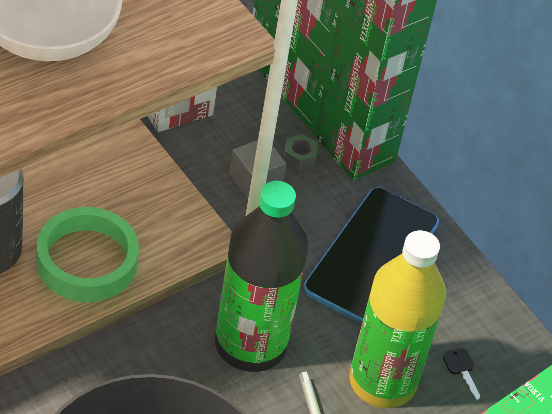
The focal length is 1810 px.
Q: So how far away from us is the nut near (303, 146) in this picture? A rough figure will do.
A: 186 cm
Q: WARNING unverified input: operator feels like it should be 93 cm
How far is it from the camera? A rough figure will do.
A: 186 cm
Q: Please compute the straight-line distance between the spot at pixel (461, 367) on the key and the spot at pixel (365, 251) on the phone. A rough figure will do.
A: 16 cm
